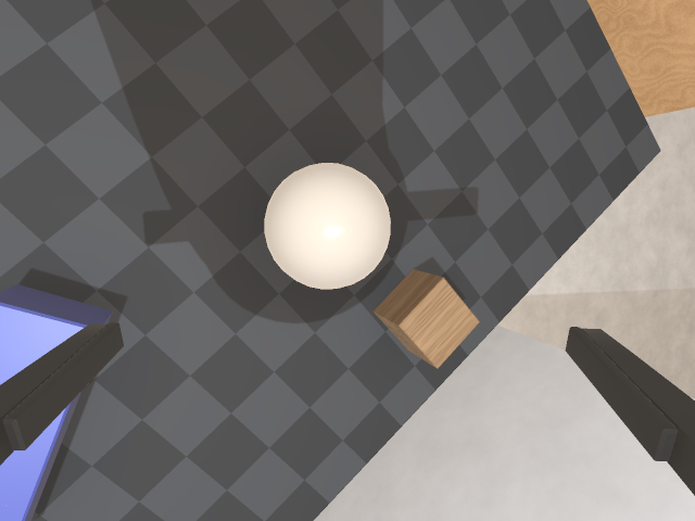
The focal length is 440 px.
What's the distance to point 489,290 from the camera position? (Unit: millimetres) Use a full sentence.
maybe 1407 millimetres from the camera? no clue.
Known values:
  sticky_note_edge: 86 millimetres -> The camera is separated from point 489,290 by 269 millimetres.
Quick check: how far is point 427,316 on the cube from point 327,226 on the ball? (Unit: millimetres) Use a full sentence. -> Between point 427,316 on the cube and point 327,226 on the ball, the distance is 77 millimetres.
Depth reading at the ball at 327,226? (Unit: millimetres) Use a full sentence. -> Along the camera's viewing axis, the ball at 327,226 is 173 millimetres out.
